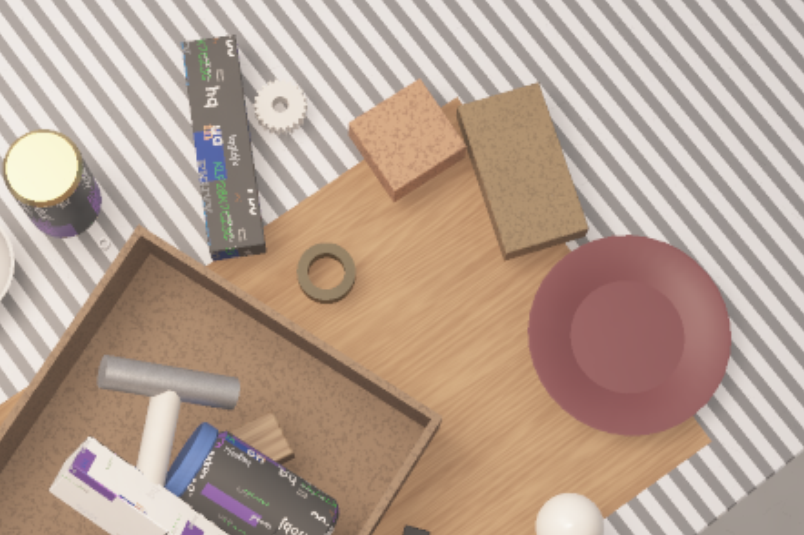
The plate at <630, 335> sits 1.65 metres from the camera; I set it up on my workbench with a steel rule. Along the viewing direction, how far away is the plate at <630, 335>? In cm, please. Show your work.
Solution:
Depth = 165.0 cm, as given
So the depth is 165.0 cm.
